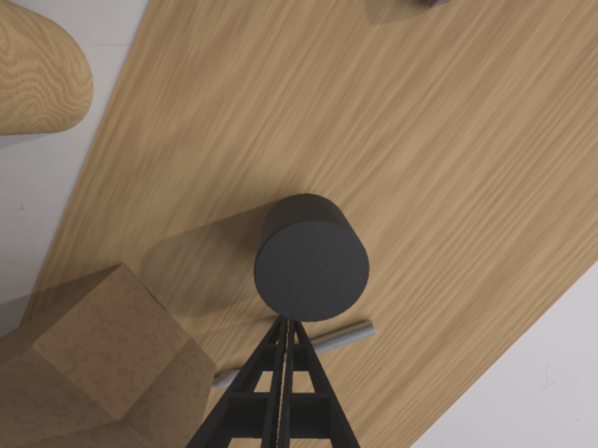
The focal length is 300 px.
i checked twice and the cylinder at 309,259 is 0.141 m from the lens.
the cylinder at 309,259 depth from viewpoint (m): 0.141
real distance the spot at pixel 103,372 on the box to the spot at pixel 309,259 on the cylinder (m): 0.111
